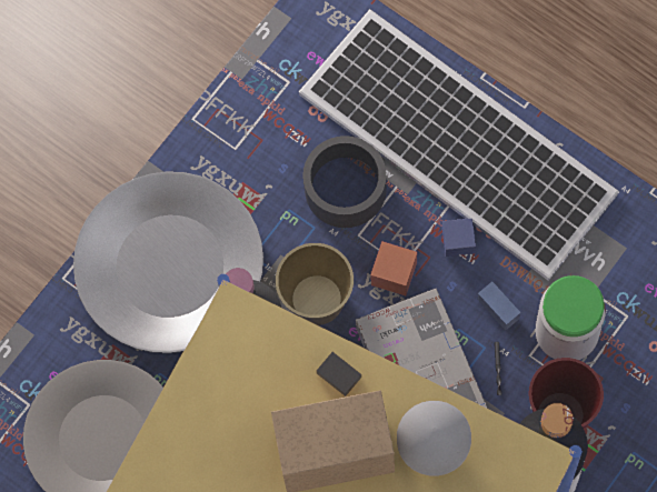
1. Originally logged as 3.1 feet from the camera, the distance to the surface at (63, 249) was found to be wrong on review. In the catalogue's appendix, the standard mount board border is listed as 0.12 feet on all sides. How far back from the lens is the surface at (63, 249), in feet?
The depth at the surface at (63, 249) is 11.2 feet.
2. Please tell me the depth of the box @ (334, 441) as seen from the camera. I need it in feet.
The z-distance from the camera to the box @ (334, 441) is 6.7 feet.
